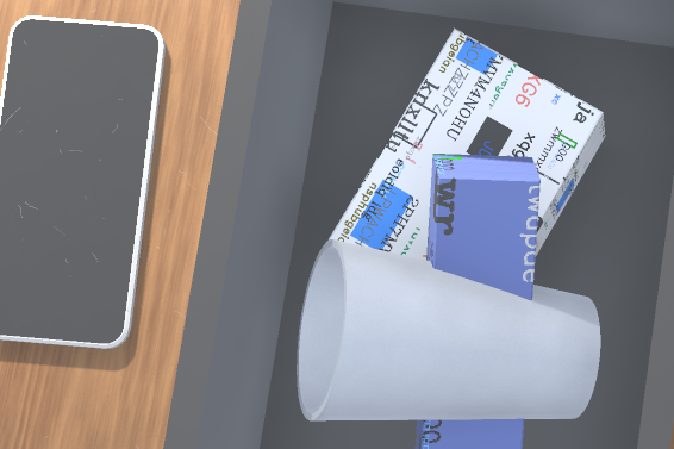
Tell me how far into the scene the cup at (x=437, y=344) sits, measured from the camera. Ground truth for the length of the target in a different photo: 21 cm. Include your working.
Physical size: about 13.0 cm
Endpoints: (299, 329), (599, 329)
Apparent size = 599 - 299 = 300 px
Focal length: about 2490 px
Depth = focal length * physical size / apparent size = 2490 * 13.0 / 300 = 107.9 cm
